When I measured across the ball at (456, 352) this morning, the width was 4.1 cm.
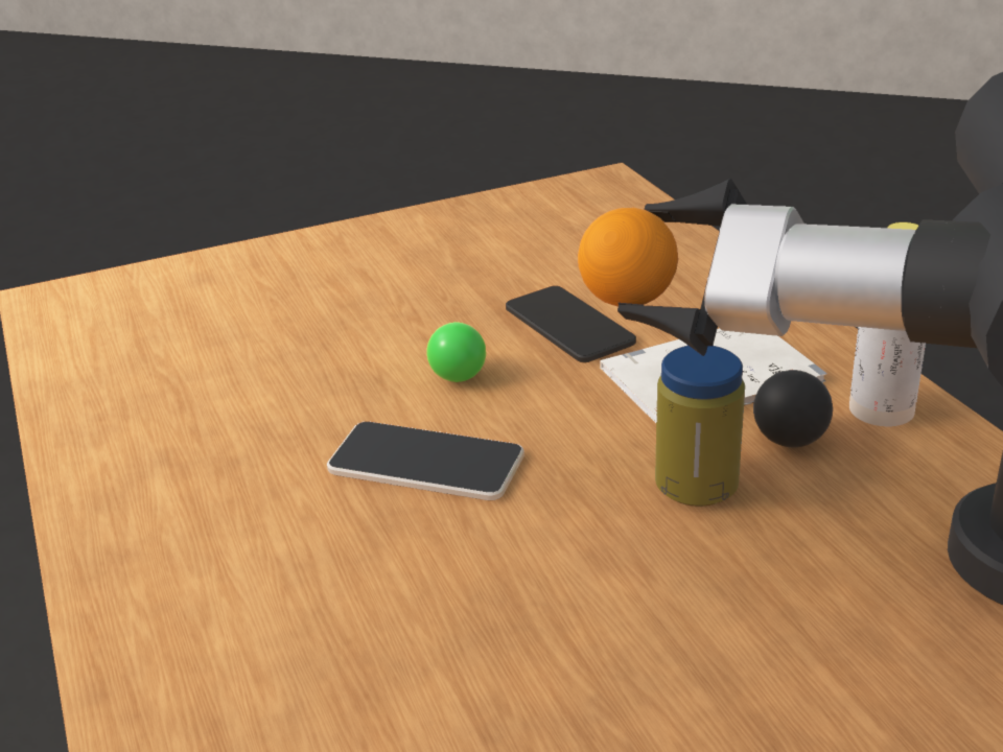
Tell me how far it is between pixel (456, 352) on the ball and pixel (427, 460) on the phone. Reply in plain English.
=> 9.7 cm
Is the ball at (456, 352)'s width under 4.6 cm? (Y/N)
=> Y
